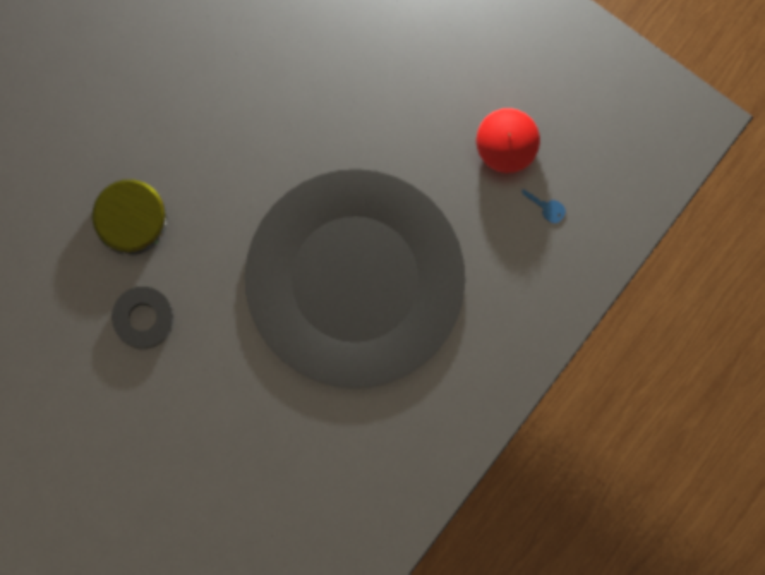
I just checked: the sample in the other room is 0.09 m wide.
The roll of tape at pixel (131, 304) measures 0.07 m across.
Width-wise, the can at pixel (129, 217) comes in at 0.08 m.
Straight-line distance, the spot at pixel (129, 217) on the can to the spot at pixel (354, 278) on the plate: 0.27 m.
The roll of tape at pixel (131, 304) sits 3.64 m from the camera.
